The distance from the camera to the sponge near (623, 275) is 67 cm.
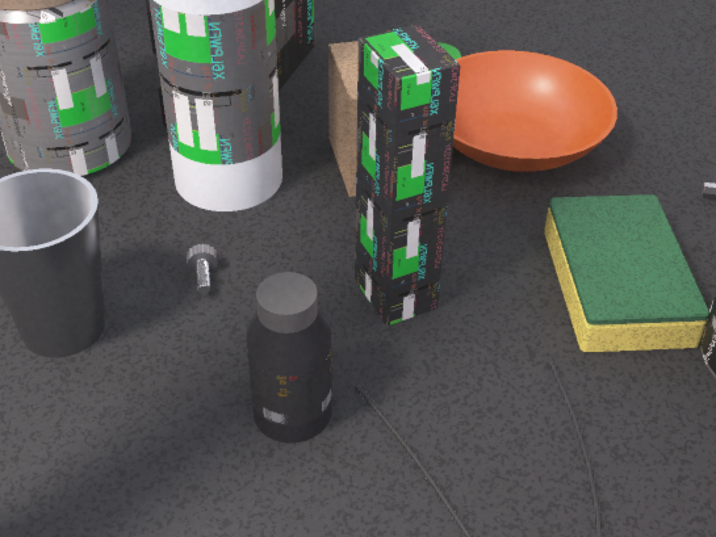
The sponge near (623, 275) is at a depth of 67 cm.
